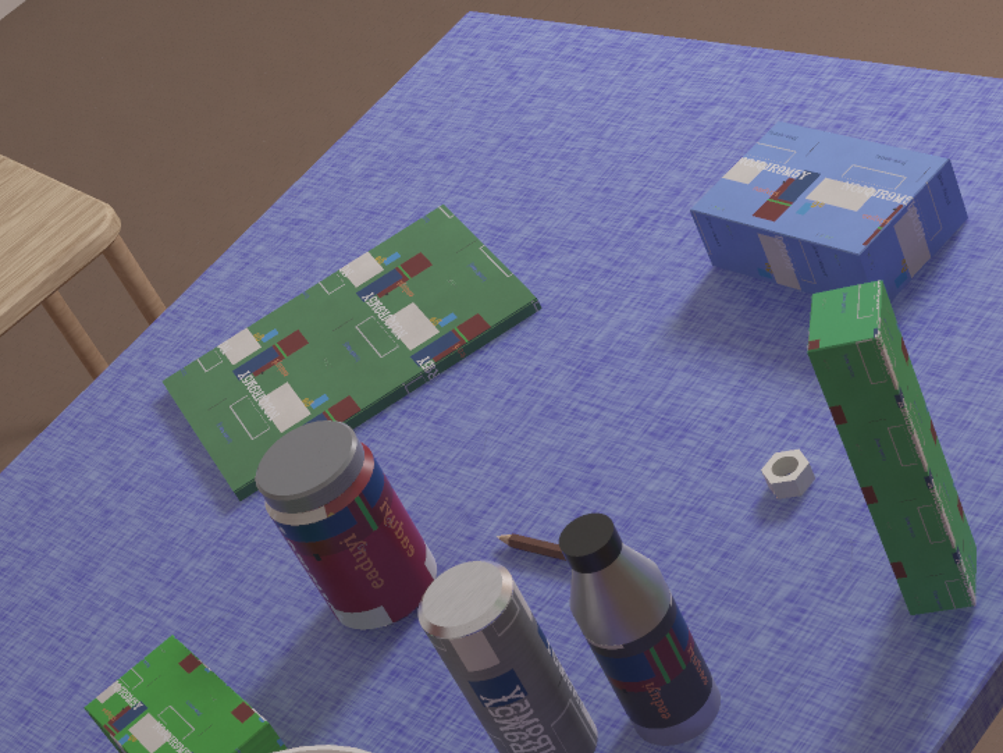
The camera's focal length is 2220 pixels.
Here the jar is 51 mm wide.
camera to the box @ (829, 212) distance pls 1025 mm
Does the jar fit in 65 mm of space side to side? yes
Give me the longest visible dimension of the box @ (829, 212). 117 mm
